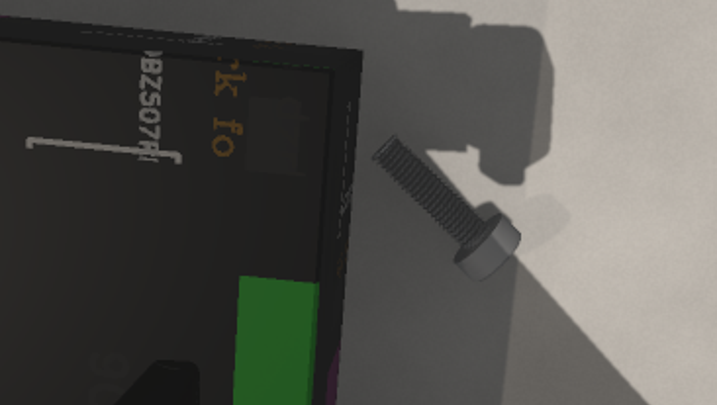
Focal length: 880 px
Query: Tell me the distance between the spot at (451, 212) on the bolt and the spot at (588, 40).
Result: 4.8 centimeters
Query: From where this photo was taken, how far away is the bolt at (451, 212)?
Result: 19.1 centimeters
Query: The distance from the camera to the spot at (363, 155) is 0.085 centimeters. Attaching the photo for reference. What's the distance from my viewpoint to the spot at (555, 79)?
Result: 19.1 centimeters
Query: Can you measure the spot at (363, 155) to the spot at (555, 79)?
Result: 4.7 centimeters
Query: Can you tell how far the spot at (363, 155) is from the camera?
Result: That 0.085 centimeters doesn't fit this picture. I'd estimate 20.1 centimeters.
